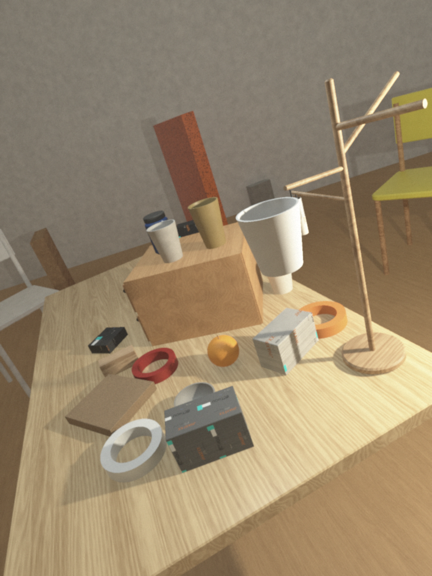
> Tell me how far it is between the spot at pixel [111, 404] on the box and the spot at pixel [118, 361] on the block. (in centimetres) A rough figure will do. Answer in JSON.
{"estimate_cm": 14}
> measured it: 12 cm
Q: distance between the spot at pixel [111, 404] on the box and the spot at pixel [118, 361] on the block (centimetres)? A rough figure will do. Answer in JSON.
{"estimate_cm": 12}
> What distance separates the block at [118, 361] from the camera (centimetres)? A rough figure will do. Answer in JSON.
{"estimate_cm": 76}
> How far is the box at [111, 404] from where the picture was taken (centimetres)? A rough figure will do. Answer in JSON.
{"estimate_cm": 66}
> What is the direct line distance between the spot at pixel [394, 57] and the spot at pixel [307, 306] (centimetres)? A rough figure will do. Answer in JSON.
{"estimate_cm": 327}
